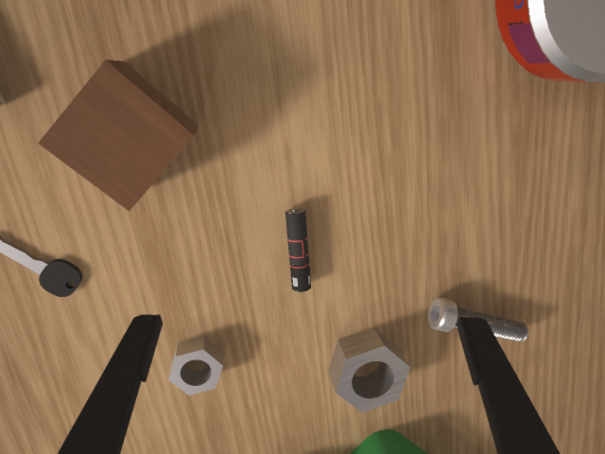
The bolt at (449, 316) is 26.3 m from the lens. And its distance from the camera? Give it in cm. About 26.3 centimetres, going by the photo. Is 26.3 m a typo?
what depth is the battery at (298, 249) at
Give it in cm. 24.4 centimetres
